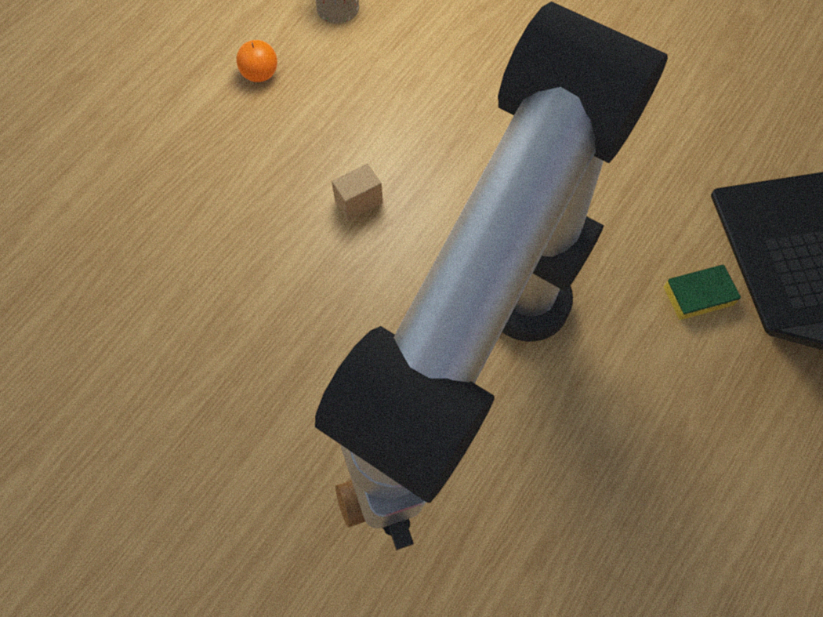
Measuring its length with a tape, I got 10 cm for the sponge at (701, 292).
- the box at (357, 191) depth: 116 cm
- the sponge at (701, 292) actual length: 10 cm
